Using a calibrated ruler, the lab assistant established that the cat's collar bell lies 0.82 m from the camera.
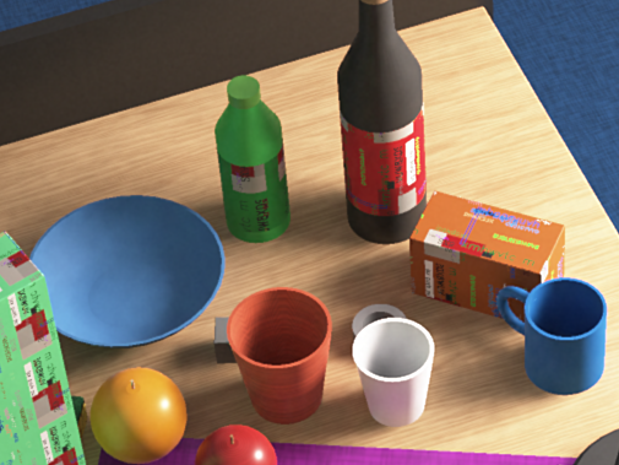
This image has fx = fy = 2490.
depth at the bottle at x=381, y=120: 2.21 m
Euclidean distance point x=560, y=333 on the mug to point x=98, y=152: 0.5 m
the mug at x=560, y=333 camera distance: 2.25 m
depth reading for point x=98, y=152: 2.44 m
